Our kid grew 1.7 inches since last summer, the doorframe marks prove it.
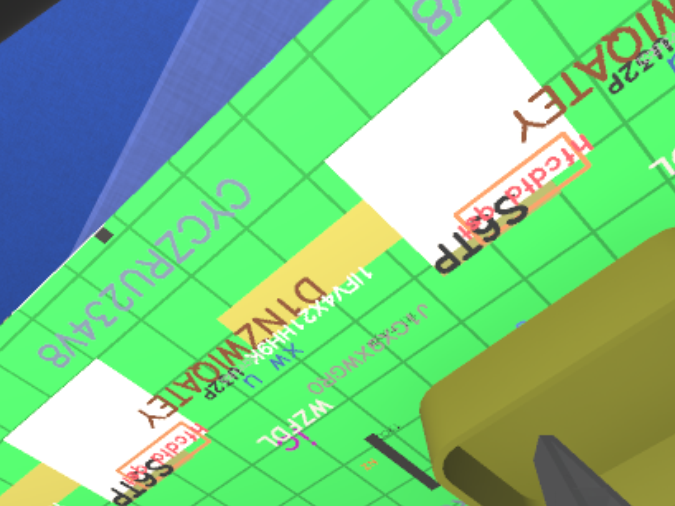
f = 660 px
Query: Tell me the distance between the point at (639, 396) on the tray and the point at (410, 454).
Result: 4.1 inches
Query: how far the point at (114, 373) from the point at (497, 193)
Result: 6.8 inches
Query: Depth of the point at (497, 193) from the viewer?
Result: 9.5 inches
